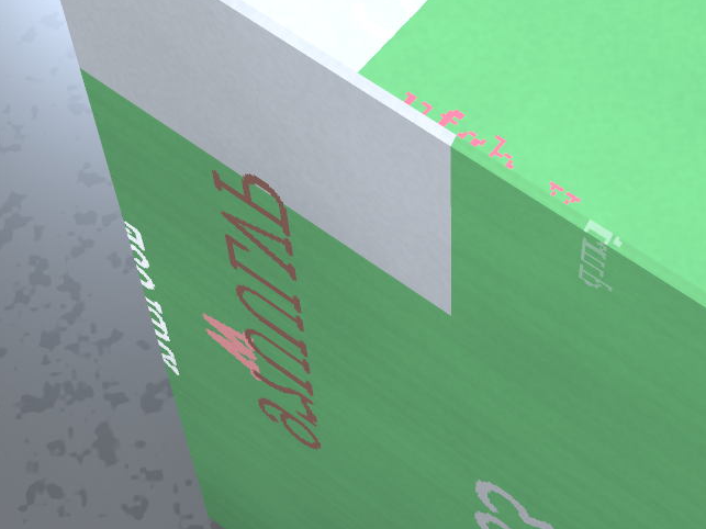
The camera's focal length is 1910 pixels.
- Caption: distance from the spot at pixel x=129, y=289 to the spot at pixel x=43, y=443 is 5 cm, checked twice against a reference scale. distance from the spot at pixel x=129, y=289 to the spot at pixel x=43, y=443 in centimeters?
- 5 cm
